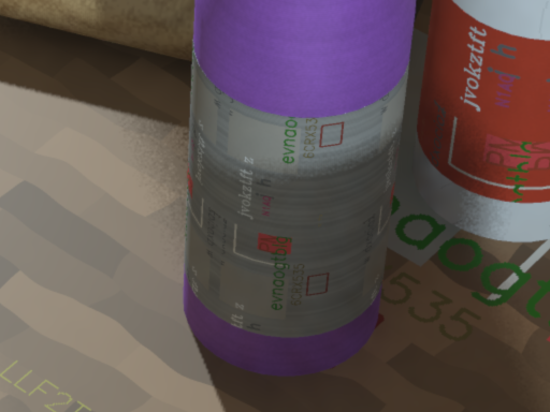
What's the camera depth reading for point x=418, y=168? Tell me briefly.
Somewhere near 70 cm.
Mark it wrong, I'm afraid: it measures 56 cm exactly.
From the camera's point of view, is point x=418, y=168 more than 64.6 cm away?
No.
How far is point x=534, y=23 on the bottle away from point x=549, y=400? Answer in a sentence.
I get 7.8 cm.
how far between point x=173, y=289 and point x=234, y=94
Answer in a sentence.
It comes to 7.7 cm.
